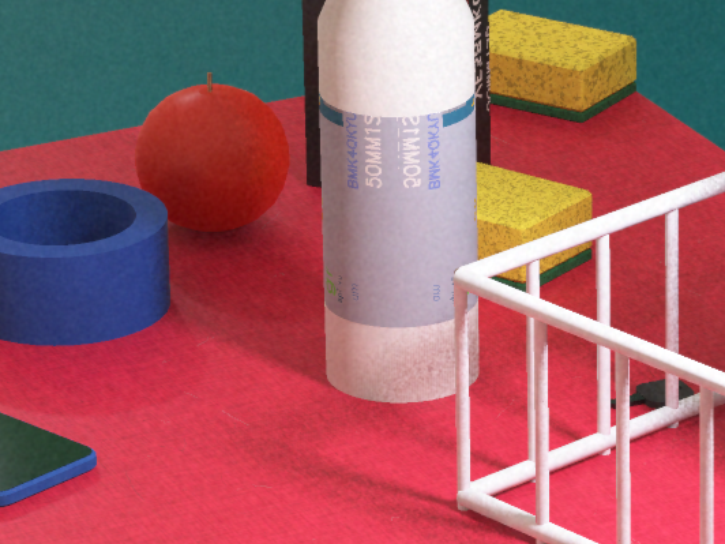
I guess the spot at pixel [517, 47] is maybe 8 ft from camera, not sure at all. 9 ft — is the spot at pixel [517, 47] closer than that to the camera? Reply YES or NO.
NO
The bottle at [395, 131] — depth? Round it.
about 9 ft
